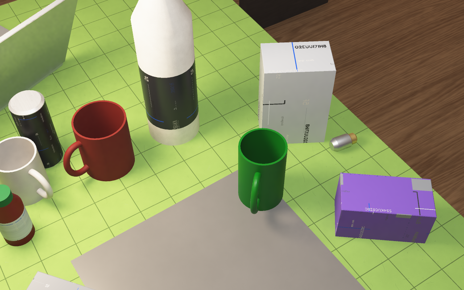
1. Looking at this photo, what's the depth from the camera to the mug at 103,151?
89.3 cm
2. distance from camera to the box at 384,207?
82.7 cm
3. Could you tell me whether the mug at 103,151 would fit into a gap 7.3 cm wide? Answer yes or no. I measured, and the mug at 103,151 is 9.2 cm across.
No
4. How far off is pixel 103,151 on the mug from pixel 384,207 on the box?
41.9 cm
